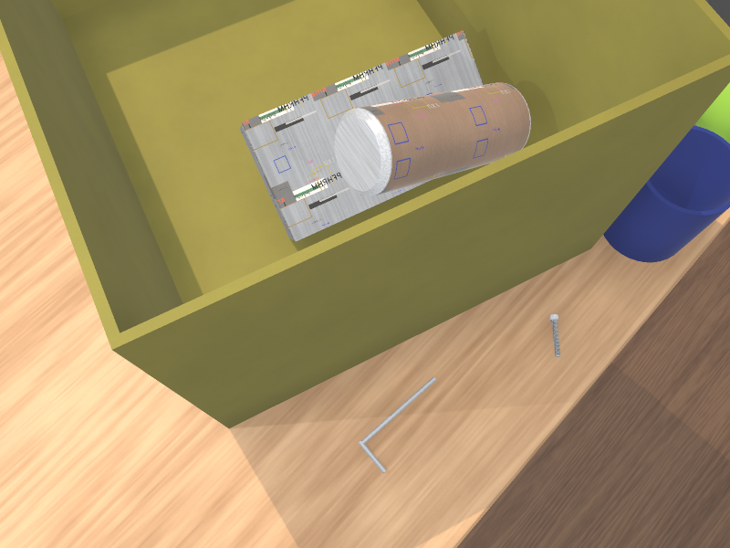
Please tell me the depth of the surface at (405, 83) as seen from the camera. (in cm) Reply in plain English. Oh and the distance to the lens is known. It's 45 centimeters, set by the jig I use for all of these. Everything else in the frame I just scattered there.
In camera coordinates, the surface at (405, 83) has a depth of 45 centimeters.
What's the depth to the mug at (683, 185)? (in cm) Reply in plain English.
The distance between the lens and the mug at (683, 185) is 47 centimeters.
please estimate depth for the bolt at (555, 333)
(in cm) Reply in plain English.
The z-distance from the camera to the bolt at (555, 333) is 45 centimeters.
